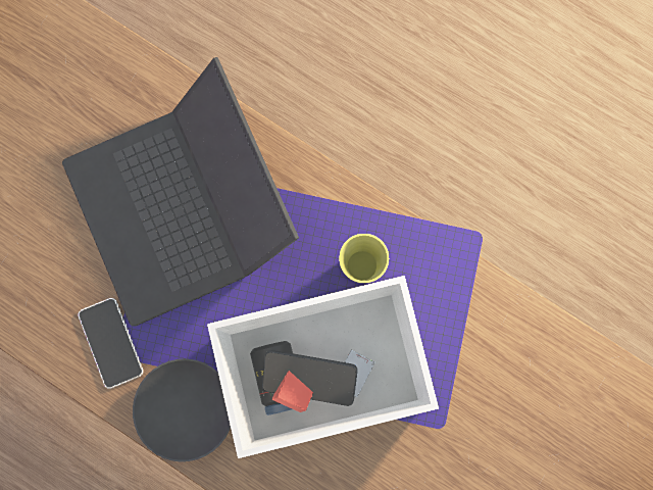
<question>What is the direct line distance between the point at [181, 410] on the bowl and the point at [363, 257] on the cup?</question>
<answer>0.4m</answer>
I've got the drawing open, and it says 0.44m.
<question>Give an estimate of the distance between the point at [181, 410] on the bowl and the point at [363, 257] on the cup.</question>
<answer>0.44m</answer>
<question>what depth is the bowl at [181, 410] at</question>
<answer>1.78m</answer>
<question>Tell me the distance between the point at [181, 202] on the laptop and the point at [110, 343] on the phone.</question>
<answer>0.29m</answer>
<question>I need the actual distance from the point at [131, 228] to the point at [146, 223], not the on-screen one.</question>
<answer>0.03m</answer>
